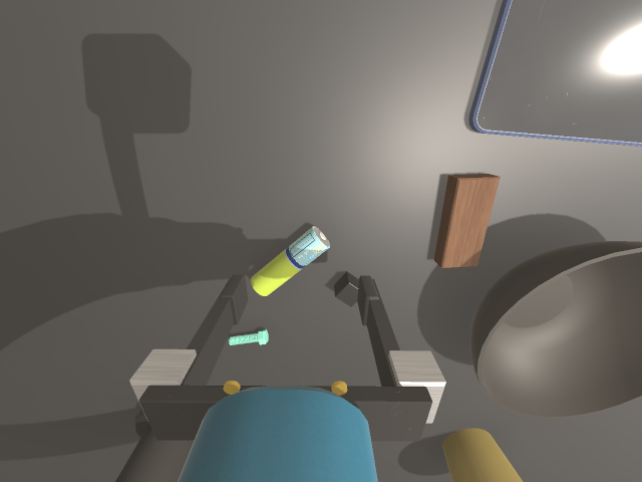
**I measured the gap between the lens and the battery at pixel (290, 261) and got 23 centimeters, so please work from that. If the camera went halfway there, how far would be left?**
11.5 centimeters

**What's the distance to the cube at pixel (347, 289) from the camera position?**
about 24.7 centimeters

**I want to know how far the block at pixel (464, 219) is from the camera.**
about 21.8 centimeters

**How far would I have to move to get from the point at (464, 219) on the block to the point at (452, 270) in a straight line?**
about 6.9 centimeters

